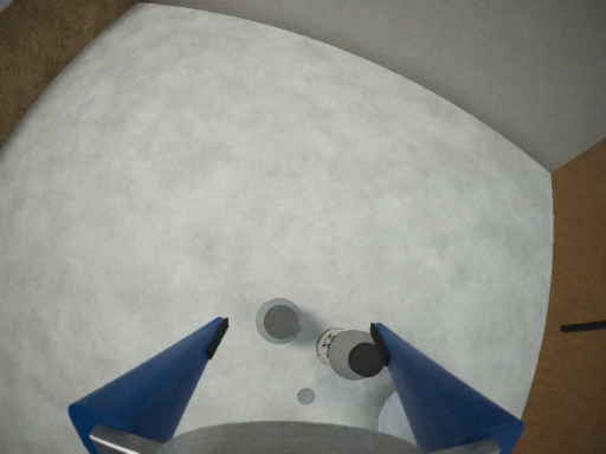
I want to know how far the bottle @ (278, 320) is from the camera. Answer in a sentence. Seen from the camera, the bottle @ (278, 320) lies at a depth of 23.5 centimeters.
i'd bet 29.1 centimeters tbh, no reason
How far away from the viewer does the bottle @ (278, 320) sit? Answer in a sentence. The distance from the camera to the bottle @ (278, 320) is 23.5 centimeters.
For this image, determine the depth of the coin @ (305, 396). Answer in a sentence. Along the camera's viewing axis, the coin @ (305, 396) is 30.3 centimeters out.
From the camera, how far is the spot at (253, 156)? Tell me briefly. The camera depth at the spot at (253, 156) is 39 centimeters.
